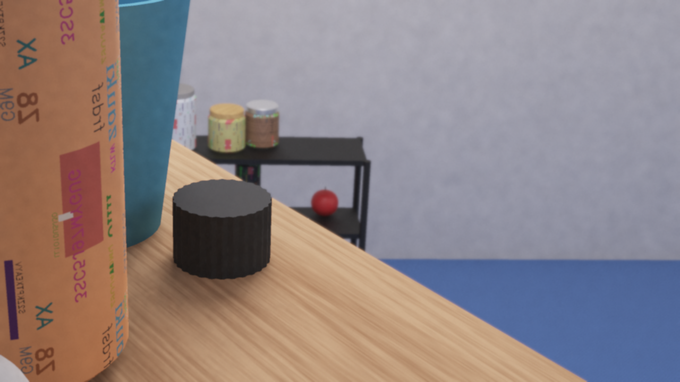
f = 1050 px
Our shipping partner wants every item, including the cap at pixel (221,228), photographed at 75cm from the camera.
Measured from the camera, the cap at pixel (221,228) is 37.8cm away.
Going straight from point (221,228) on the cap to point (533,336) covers 290.6cm.
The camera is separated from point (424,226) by 359.5cm.
